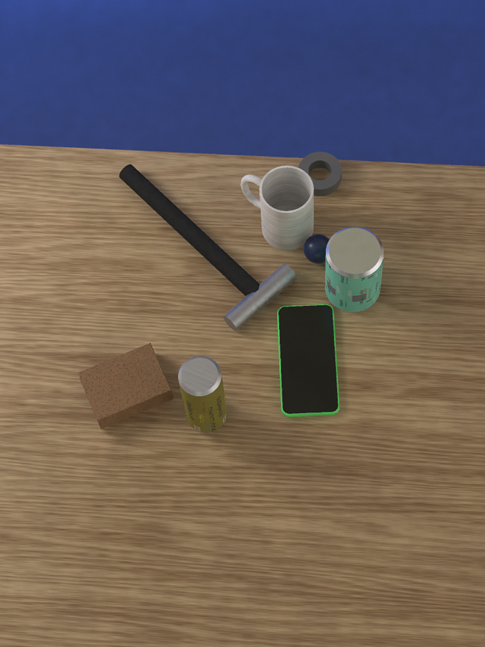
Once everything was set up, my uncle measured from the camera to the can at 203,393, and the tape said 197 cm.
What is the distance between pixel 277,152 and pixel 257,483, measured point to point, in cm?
97
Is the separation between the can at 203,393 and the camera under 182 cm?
no
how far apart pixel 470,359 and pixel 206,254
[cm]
42
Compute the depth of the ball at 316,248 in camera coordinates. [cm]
217
